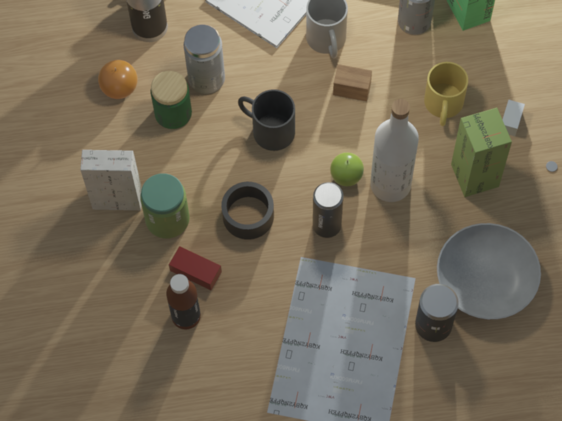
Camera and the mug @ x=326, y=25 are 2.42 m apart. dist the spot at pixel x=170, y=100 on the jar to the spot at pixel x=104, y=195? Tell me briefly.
0.19 m
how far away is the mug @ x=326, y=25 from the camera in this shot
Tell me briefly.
It's 2.42 m, as stated.
